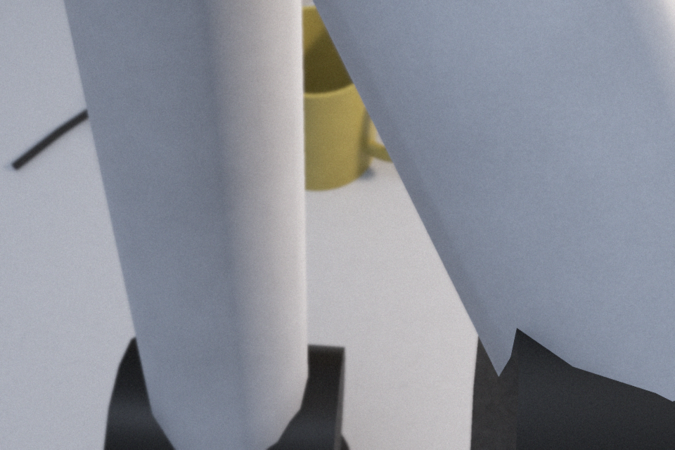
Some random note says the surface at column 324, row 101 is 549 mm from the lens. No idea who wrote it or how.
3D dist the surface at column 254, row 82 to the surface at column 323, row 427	173 mm
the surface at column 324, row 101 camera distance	554 mm
